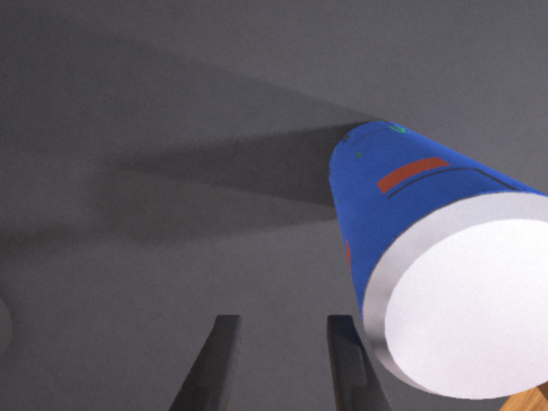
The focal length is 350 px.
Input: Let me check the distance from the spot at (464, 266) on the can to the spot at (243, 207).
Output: Somewhere around 0.154 meters.
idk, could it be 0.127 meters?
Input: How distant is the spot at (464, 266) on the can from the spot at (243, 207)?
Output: Straight line: 0.154 meters.
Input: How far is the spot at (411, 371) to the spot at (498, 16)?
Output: I get 0.175 meters.
